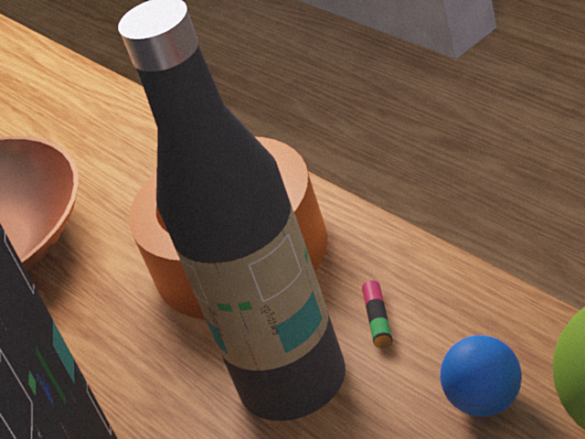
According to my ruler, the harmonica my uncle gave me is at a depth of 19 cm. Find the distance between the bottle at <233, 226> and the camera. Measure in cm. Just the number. 56.9
